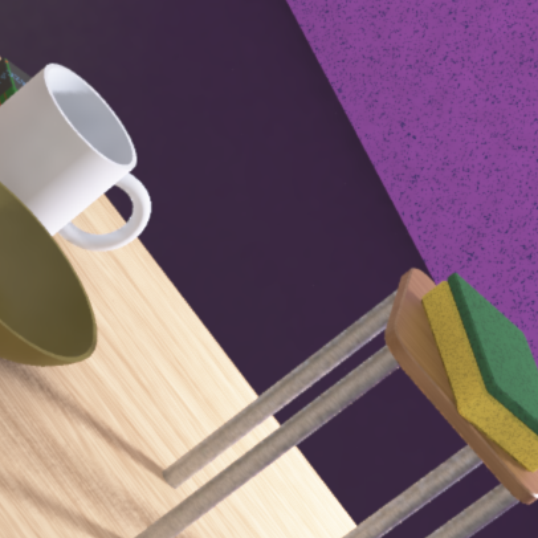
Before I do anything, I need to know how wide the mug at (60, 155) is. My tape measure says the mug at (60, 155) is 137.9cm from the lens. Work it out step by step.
Distance ≈ 137.9 cm (from the question)
Opposite edges: (2, 103), (146, 223)
Size in the image = √((146 - 2)² + (223 - 103)²) = 187 px
Focal length ≈ 2410 px
Real size = distance · size in the image / focal length = 137.9 · 187 / 2410 = 10.7 cm
